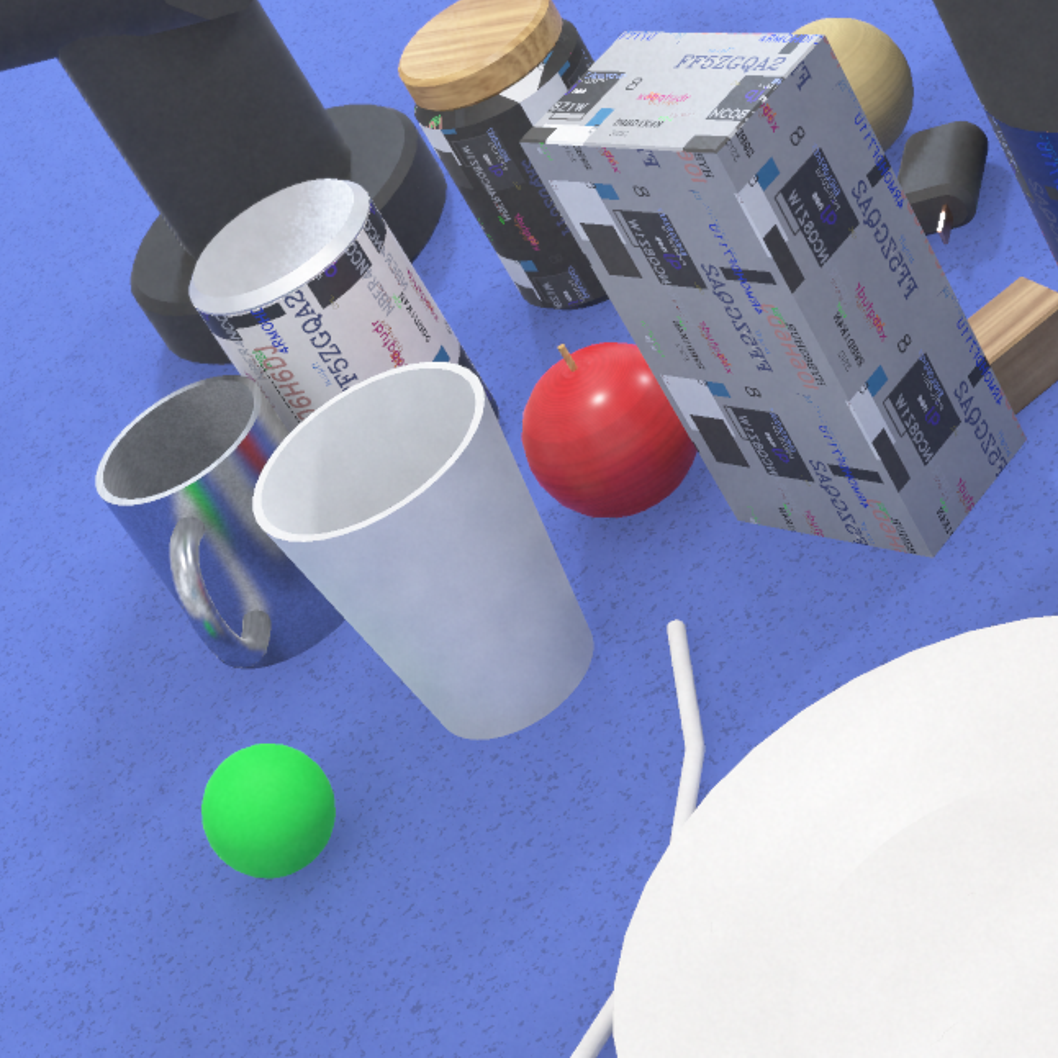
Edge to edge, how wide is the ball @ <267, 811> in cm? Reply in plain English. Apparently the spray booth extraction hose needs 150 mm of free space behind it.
The width of the ball @ <267, 811> is 4.2cm.
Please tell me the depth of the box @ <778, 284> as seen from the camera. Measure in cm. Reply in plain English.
The distance between the lens and the box @ <778, 284> is 84.6cm.
